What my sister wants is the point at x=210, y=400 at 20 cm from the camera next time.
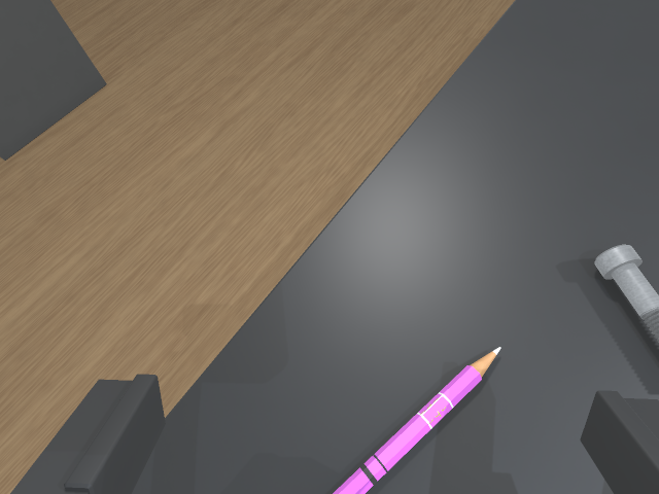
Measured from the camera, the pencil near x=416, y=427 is 16 cm away.
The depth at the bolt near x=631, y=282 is 17 cm.
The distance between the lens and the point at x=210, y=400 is 18 cm.
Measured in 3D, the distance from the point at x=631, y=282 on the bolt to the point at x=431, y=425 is 10 cm.
